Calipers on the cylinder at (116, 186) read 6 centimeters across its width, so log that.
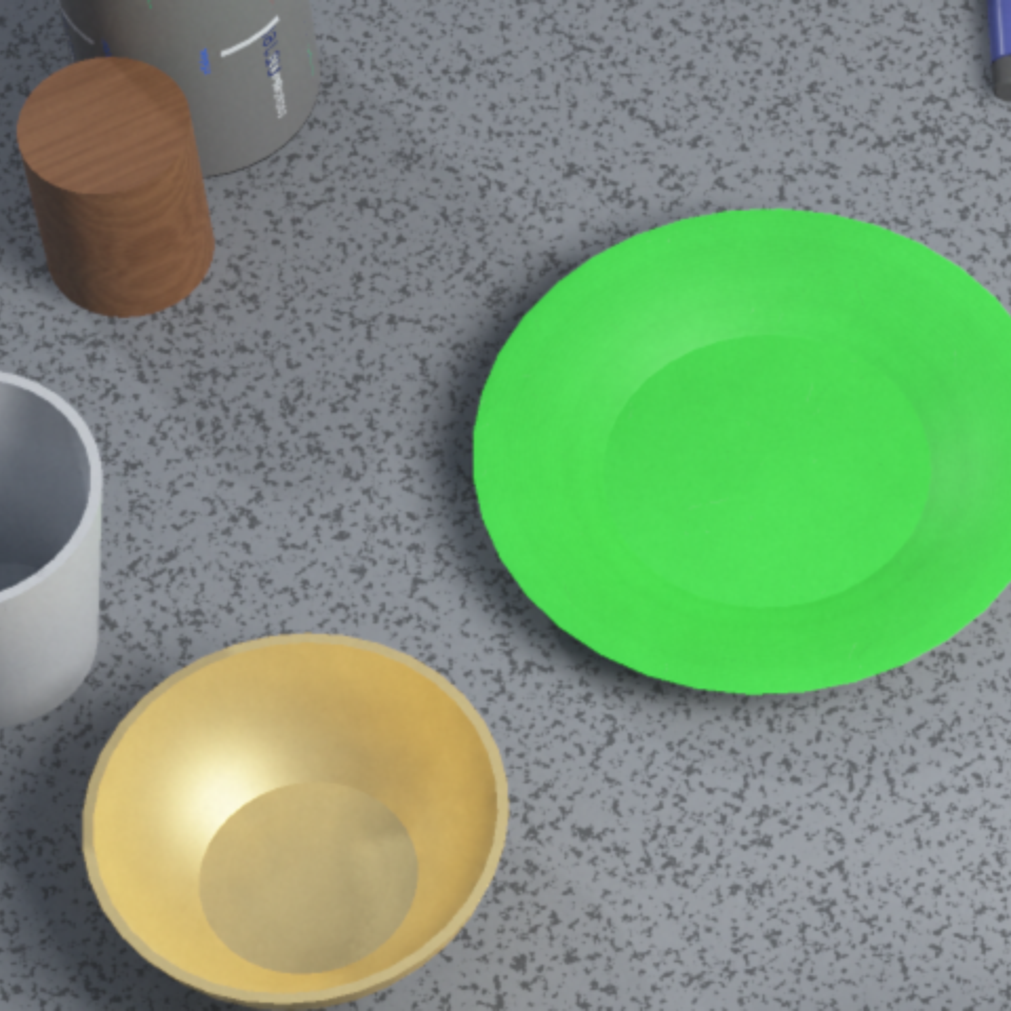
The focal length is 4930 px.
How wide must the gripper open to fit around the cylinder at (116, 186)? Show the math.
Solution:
Physical span: about 6.0 cm (from the question)
There's nothing to calculate: the width is 6.0 cm.
